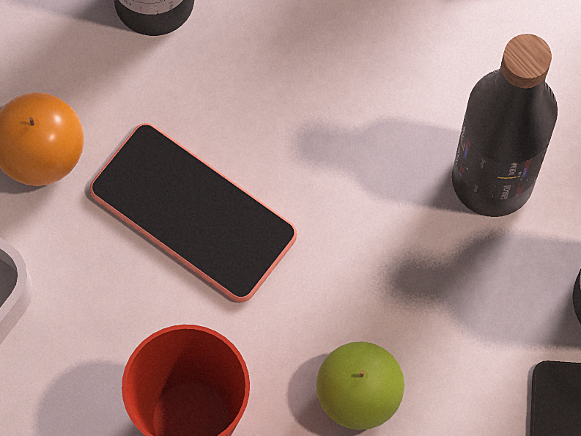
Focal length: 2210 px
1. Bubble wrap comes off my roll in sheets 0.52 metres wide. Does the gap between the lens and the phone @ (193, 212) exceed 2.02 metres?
no
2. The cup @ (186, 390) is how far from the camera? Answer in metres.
1.55 metres
